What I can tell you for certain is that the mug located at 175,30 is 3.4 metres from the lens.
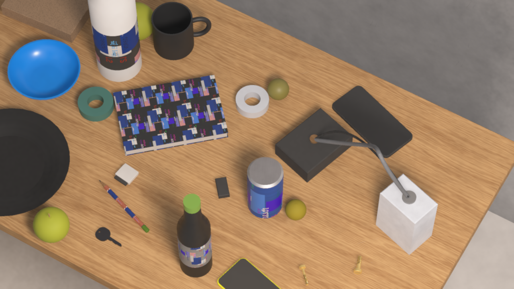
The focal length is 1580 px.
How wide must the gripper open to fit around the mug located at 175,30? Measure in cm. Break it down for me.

Depth ≈ 340.0 cm (as stated)
Opposite edges: (153, 11), (193, 45)
Size in pixels = √((193 - 153)² + (45 - 11)²) = 52 px
Real size = depth · size in pixels / focal length = 340.0 · 52 / 1580 = 11.2 cm
